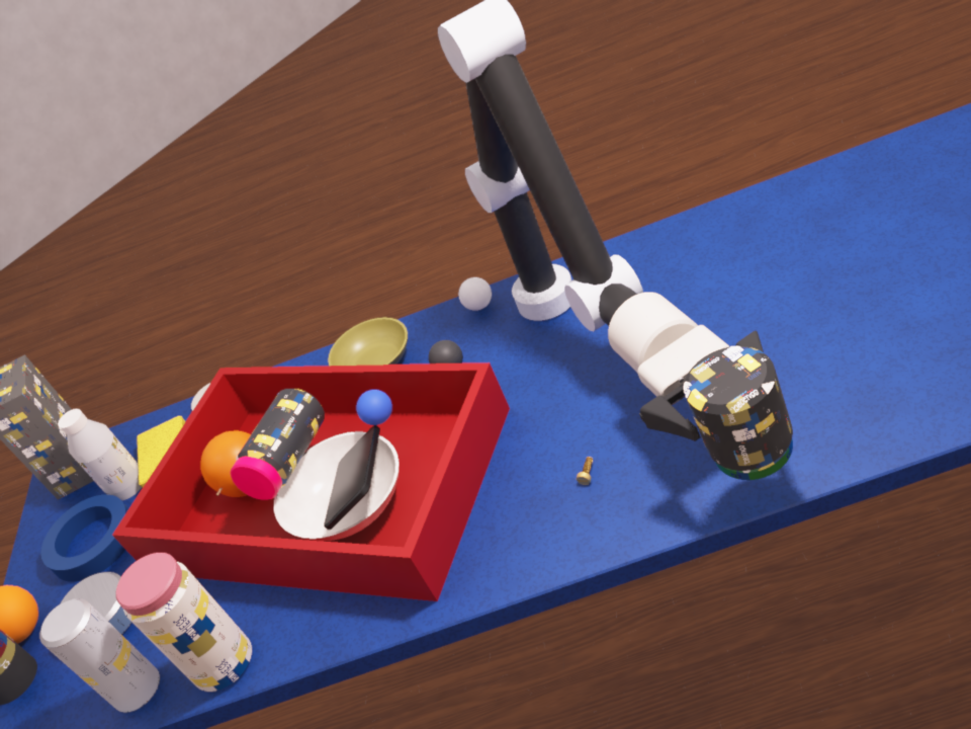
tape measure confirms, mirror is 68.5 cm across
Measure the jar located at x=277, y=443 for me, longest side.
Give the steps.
Distance ≈ 112.0 cm
Edge pixels: (246, 492), (311, 394)
Span in the image = √((311 − 246)² + (492 − 394)²) = 118 px
Focal length ≈ 1000 px
Physical span = distance × span in the image / focal length = 112.0 × 118 / 1000 = 13.2 cm
